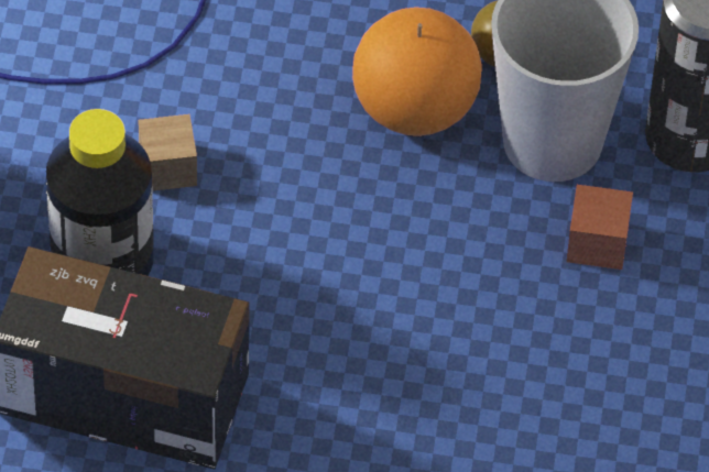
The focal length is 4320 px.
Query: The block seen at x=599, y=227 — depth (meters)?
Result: Roughly 2.39 m
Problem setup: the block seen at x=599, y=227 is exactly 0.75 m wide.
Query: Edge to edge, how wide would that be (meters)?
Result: That 0.75 m doesn't fit this picture. I'd estimate 0.03 m.
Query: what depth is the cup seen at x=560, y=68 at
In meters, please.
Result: Roughly 2.46 m
